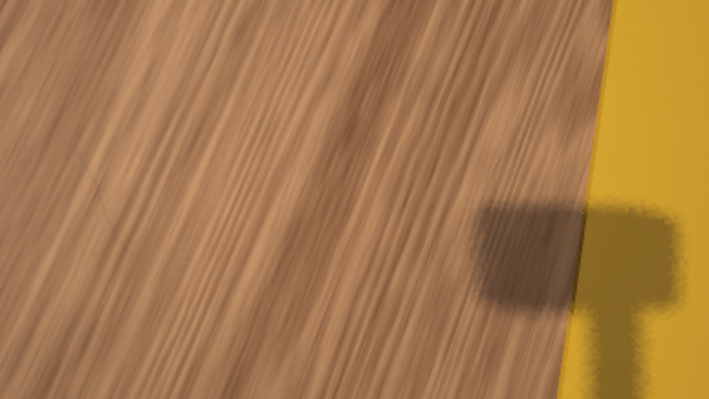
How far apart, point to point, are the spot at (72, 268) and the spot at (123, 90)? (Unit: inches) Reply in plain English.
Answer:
A straight line from the spot at (72, 268) to the spot at (123, 90) would be 1.7 inches long.
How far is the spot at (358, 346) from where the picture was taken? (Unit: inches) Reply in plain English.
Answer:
In camera coordinates, the spot at (358, 346) has a depth of 6.2 inches.
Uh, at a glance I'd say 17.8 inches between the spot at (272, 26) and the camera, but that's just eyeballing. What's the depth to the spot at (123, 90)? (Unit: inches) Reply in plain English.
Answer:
The distance from the camera to the spot at (123, 90) is 5.1 inches.
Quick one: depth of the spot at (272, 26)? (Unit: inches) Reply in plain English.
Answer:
Measured from the camera, the spot at (272, 26) is 5.8 inches away.
